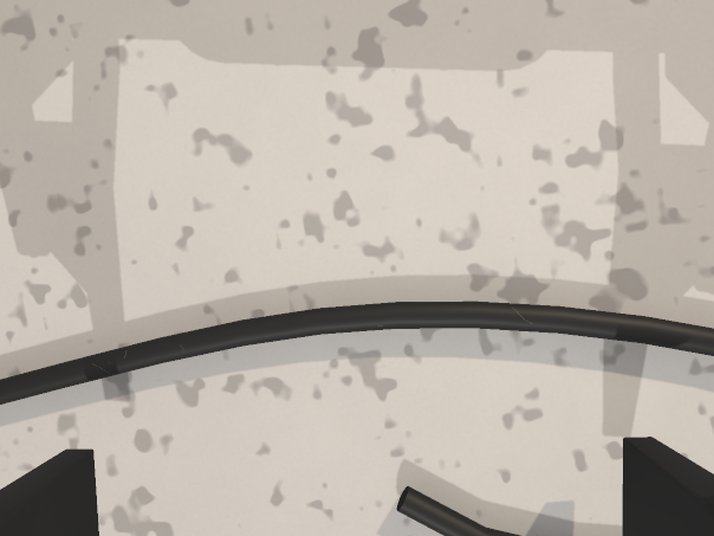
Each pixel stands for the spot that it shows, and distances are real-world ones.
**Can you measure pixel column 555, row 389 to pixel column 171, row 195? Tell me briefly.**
3.9 inches or so.

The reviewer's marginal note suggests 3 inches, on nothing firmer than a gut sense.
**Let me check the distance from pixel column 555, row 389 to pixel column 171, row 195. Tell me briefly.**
Close to 3.9 inches.

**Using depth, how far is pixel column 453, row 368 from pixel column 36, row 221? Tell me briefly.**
4.1 inches

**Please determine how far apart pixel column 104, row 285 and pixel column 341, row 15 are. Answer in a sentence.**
It's about 3.3 inches.

